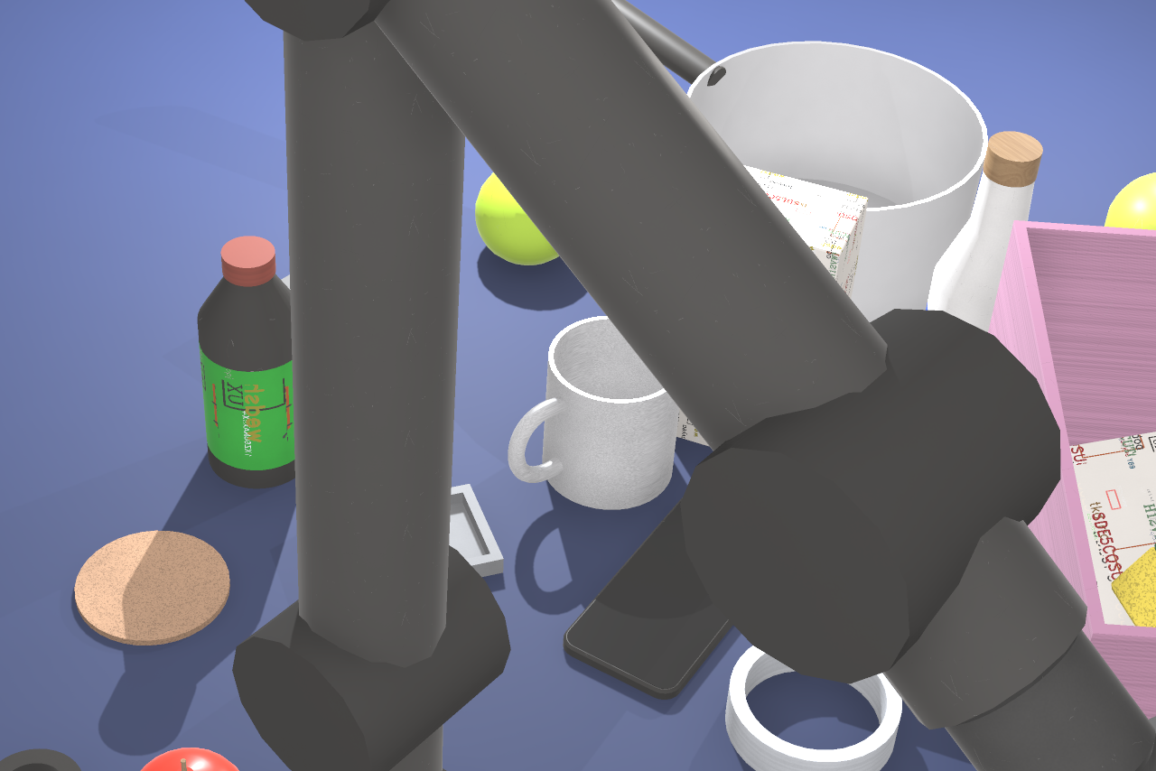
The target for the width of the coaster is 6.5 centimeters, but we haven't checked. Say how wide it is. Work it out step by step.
Depth: about 118.9 cm
Opposite edges: (75, 588), (229, 588)
Size in the image = 229 - 75 = 154 px
Focal length: about 2120 px
Actual size = depth * size in the image / focal length = 118.9 * 154 / 2120 = 8.6 cm
